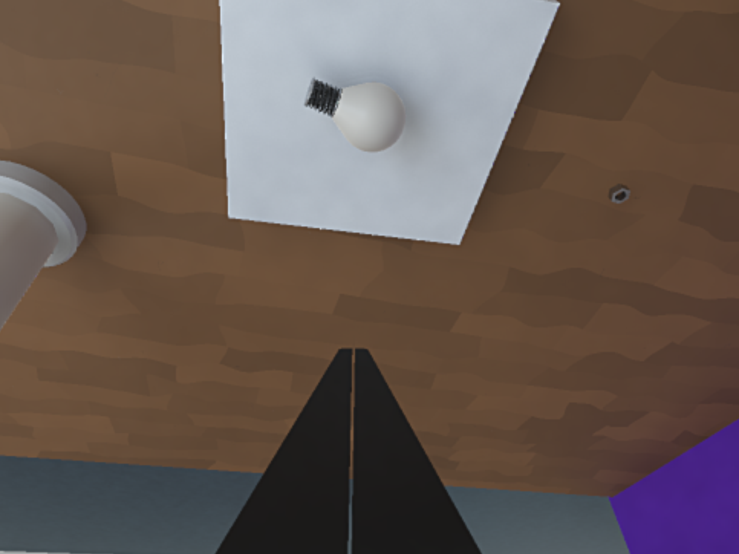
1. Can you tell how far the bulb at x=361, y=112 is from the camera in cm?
Estimated at 24.9 centimeters.
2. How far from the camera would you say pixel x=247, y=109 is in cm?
28 centimeters.
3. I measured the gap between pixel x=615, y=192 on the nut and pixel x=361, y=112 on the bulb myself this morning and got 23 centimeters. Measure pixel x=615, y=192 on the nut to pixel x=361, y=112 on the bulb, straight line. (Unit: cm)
It comes to 23 centimeters.
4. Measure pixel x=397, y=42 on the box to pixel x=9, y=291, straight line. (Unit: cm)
30.1 centimeters
